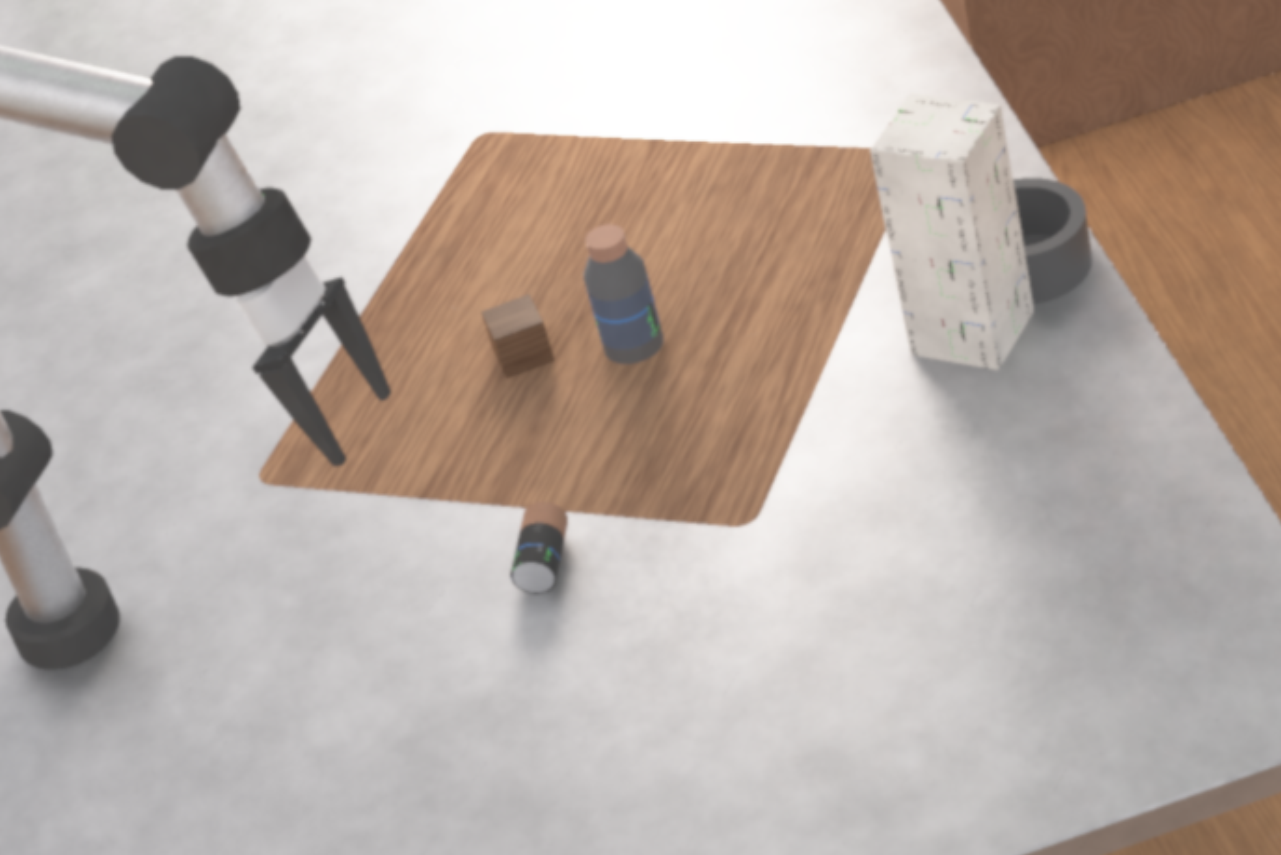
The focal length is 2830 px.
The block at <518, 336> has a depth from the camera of 2.19 m.
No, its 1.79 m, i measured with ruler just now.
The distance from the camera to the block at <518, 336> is 1.79 m.
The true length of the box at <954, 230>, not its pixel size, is 0.17 m.
